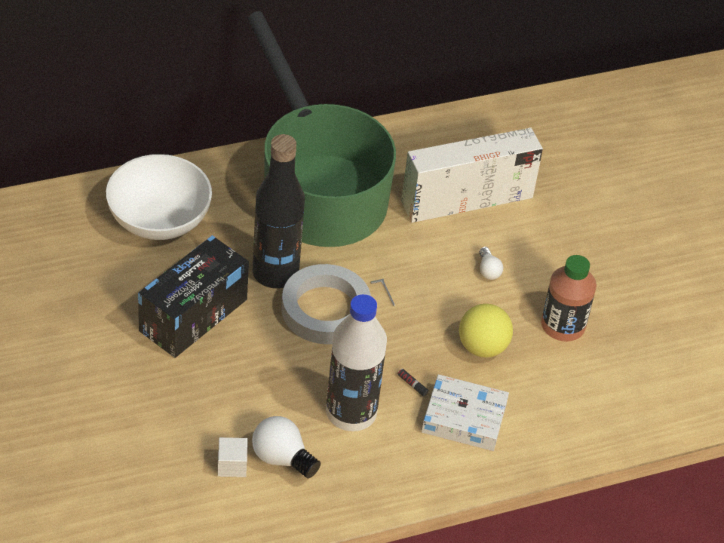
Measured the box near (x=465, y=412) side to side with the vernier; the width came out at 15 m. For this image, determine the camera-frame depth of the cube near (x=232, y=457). around 2.22 m
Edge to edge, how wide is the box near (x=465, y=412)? 15 m can't be right. It looks like about 0.09 m.
